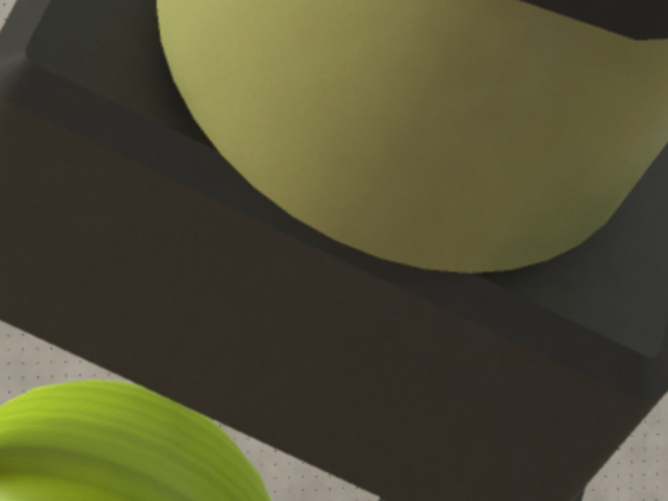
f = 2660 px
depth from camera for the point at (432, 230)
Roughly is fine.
Close to 30 centimetres.
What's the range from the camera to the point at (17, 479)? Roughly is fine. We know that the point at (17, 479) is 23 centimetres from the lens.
From what you told me, 23 centimetres.
